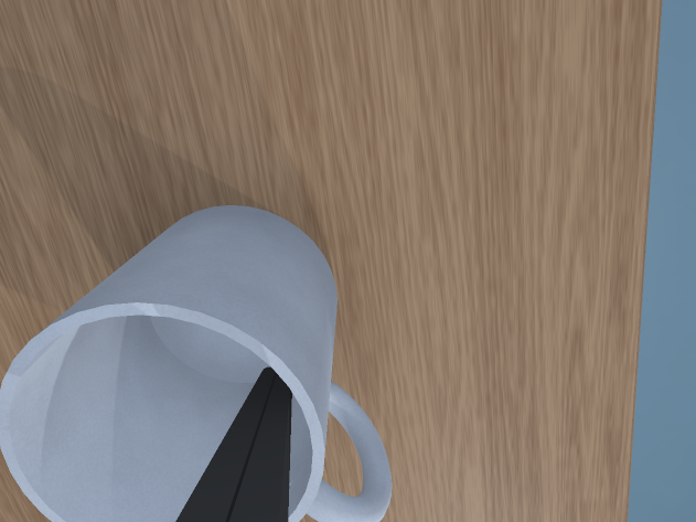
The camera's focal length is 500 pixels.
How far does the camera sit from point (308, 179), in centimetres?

Point (308, 179) sits about 18.7 cm away.

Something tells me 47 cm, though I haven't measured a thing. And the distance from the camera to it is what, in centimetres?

It's roughly 18.7 cm from the lens.

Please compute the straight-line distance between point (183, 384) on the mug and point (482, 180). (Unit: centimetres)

About 14.1 cm.

